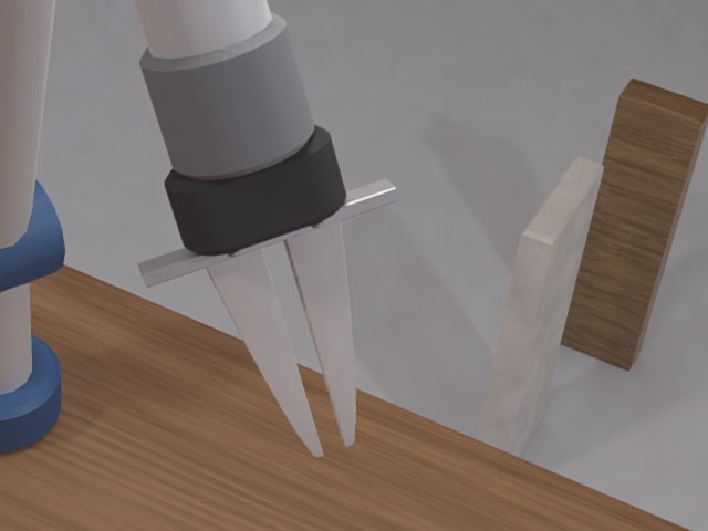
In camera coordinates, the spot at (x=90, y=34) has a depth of 2.742 m.
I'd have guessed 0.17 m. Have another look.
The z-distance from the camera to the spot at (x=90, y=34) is 2.742 m.
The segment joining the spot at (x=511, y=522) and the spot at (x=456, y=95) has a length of 1.79 m.
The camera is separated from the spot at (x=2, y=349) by 0.946 m.
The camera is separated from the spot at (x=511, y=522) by 0.98 m.
